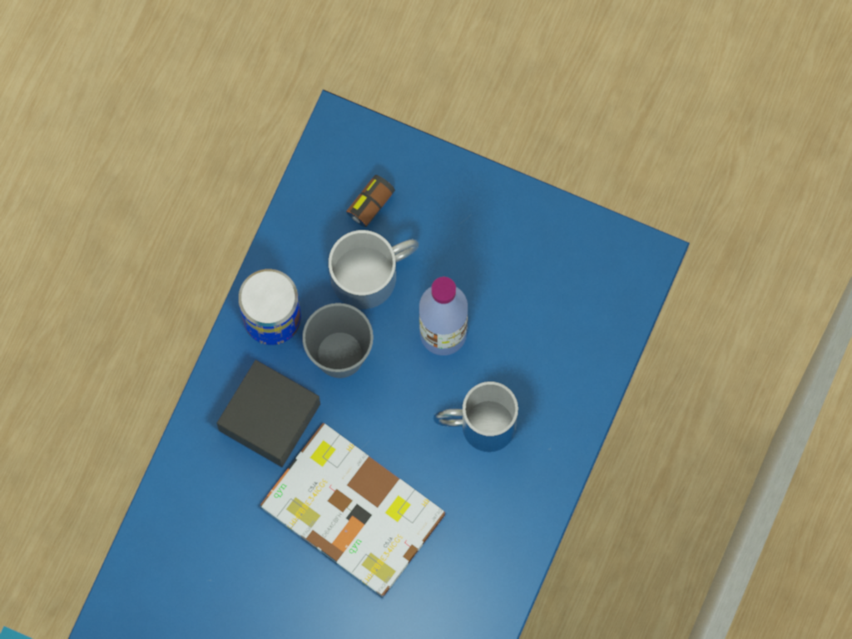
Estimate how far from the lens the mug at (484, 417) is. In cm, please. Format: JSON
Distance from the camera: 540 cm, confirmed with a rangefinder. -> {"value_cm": 540}
